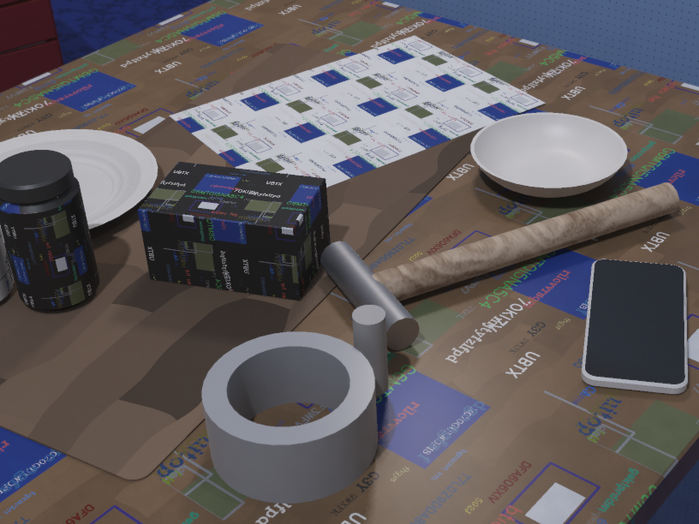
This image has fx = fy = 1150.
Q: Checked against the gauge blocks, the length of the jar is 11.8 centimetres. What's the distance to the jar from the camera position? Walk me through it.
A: Actual size ≈ 11.8 cm (as stated)
Endpoints: (27, 151), (61, 309)
Size in pixels = √((61 - 27)² + (309 - 151)²) = 162 px
Depth = focal length · actual size / size in pixels = 1150 · 11.8 / 162 = 83.8 cm
